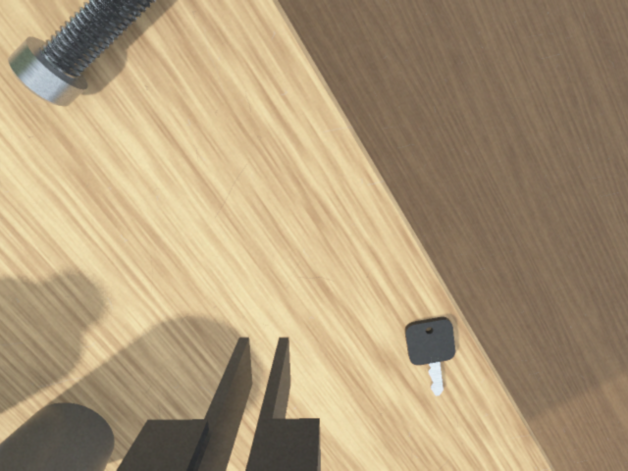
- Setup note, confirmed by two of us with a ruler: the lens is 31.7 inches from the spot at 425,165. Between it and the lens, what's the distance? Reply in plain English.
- The camera is 31.7 inches from the spot at 425,165.
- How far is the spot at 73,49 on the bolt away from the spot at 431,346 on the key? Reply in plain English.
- It comes to 6.6 inches.
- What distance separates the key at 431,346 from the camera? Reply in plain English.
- The depth is 7 inches.
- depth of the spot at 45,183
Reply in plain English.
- The camera is 6.4 inches from the spot at 45,183.
